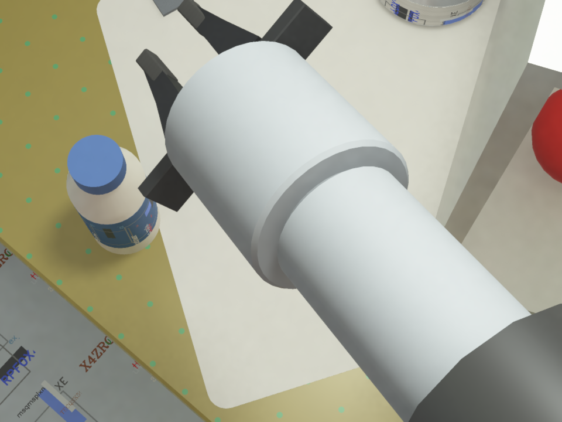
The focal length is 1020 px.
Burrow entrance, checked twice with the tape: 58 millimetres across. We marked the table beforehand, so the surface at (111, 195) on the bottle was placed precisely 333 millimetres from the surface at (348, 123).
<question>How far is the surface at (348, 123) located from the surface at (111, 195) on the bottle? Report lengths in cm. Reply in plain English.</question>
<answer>Straight-line distance, the surface at (111, 195) on the bottle to the surface at (348, 123): 33.3 cm.</answer>
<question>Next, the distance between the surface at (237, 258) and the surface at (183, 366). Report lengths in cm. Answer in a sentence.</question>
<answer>Measured point to point, the surface at (237, 258) and the surface at (183, 366) are 9 cm apart.</answer>
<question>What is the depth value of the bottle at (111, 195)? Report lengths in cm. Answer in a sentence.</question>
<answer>The z-distance from the camera to the bottle at (111, 195) is 67.2 cm.</answer>
